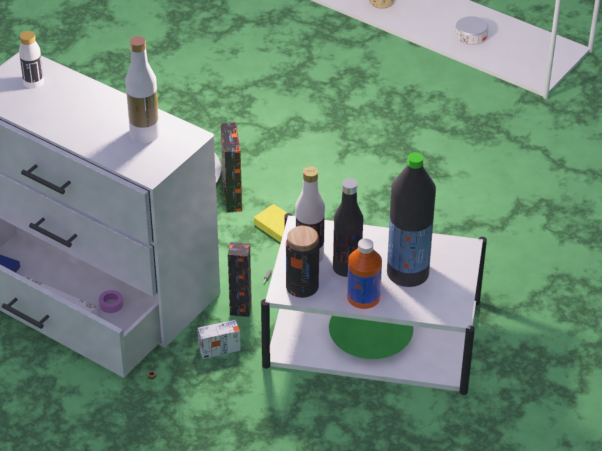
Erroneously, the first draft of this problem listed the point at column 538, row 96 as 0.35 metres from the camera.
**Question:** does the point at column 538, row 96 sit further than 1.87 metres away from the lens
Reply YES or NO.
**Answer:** YES

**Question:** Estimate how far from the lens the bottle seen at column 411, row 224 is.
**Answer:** Roughly 3.25 metres.

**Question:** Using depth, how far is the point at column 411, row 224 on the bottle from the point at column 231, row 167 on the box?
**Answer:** Approximately 0.61 metres.

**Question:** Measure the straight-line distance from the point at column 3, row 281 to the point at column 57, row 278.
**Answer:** Approximately 0.18 metres.

